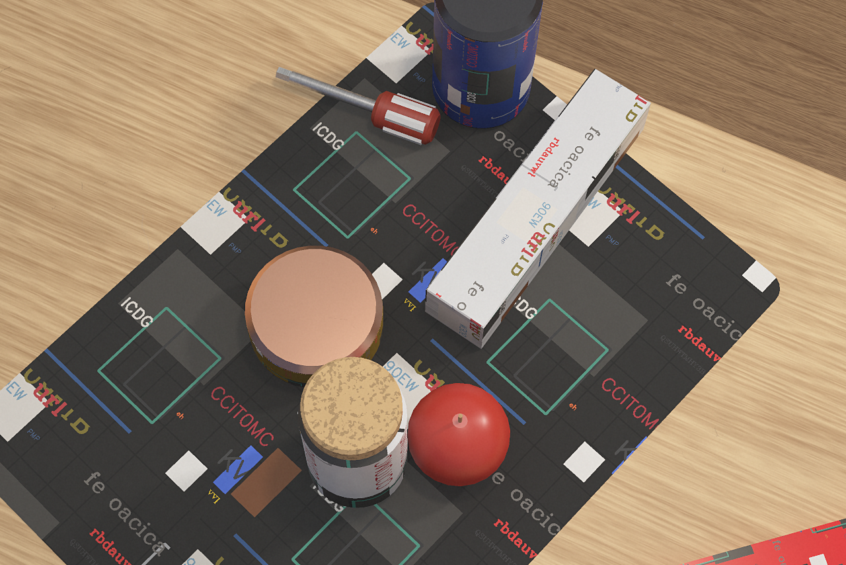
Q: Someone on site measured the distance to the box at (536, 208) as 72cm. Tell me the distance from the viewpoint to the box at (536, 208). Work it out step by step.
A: Depth ≈ 72.0 cm (given)
No estimate is needed, so the answer is 72.0 cm.
